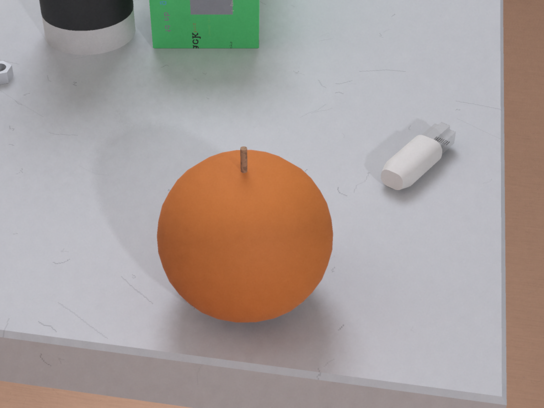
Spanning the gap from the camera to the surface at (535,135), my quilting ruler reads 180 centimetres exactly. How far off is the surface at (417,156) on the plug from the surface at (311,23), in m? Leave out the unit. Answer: 0.148
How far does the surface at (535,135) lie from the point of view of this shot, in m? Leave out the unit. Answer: 1.8
